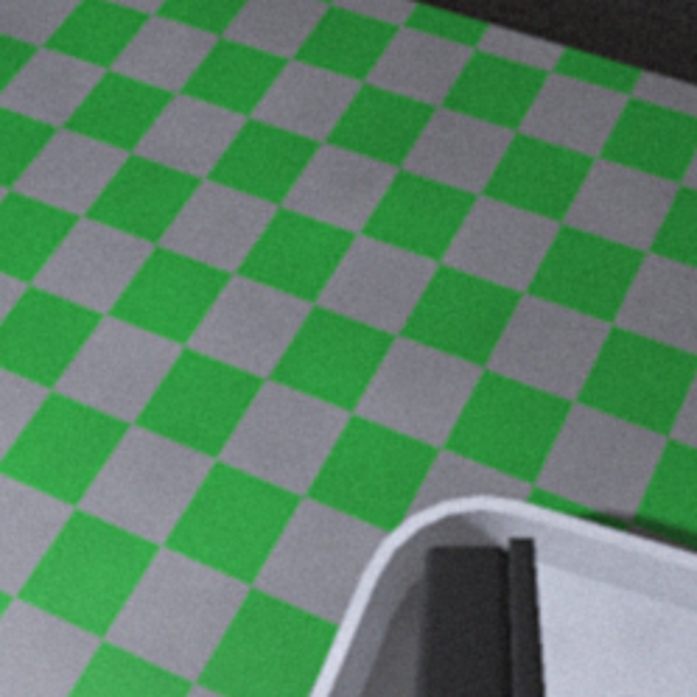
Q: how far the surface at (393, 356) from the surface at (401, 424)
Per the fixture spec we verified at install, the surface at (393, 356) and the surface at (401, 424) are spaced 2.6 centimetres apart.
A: 2.6 centimetres.
